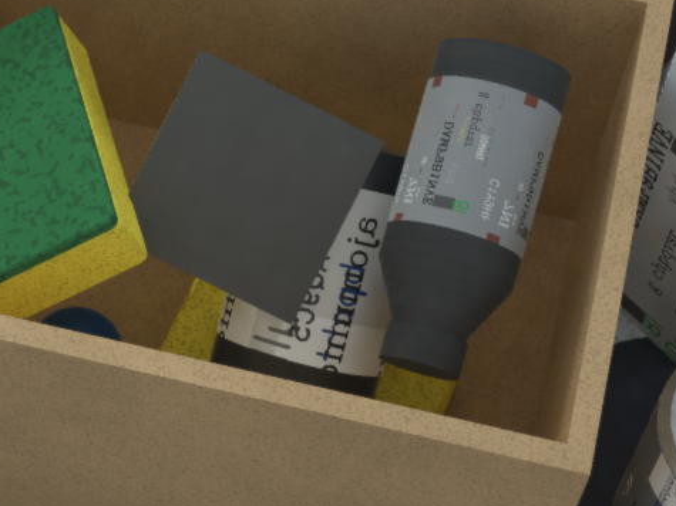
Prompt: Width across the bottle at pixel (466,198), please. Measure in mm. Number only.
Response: 49

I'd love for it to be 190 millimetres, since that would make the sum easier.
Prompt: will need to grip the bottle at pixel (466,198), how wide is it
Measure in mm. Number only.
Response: 49

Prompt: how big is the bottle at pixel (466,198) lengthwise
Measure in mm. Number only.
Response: 122

